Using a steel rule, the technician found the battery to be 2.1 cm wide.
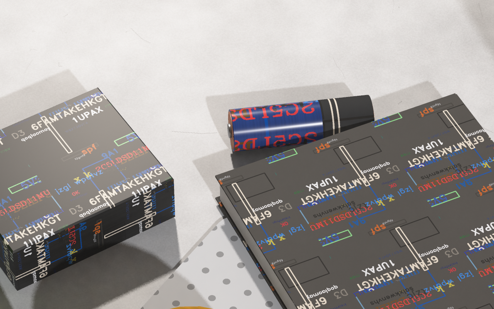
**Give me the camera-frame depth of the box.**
90.4 cm

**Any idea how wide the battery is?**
2.1 cm

